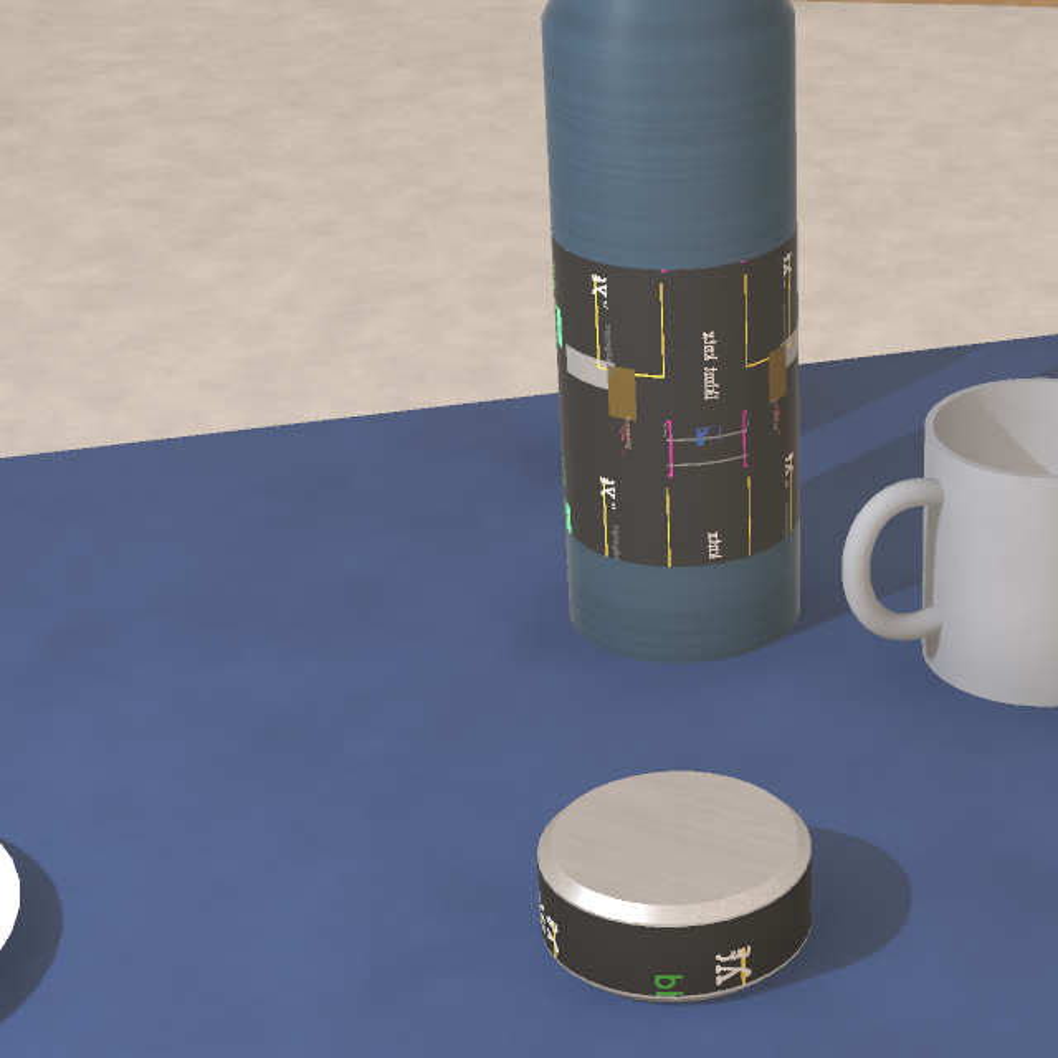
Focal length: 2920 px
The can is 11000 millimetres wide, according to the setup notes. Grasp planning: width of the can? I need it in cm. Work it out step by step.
11000 millimetres can't be right, so I'll go by the picture.
Depth ≈ 89.1 cm
Opposite edges: (539, 886), (810, 886)
Size in the image = 810 − 539 = 271 px
True size = depth × size in the image ÷ focal length = 89.1 × 271 ÷ 2920 = 8.3 cm
